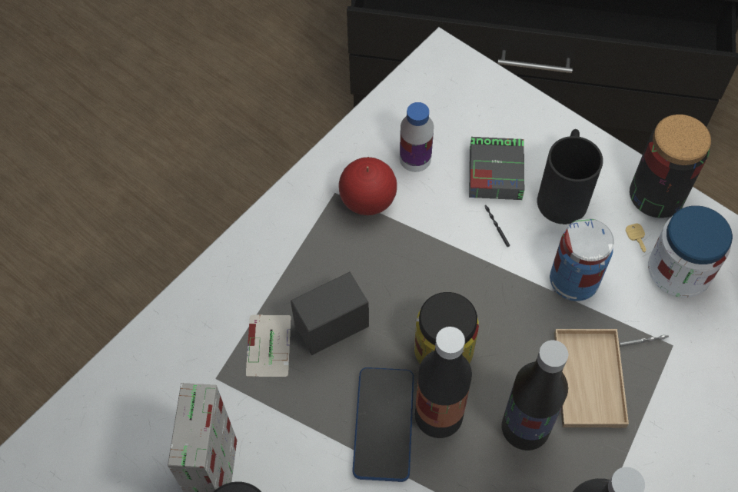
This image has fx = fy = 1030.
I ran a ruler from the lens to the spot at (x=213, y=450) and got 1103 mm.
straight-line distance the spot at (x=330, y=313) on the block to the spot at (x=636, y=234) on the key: 442 mm
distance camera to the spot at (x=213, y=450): 1103 mm
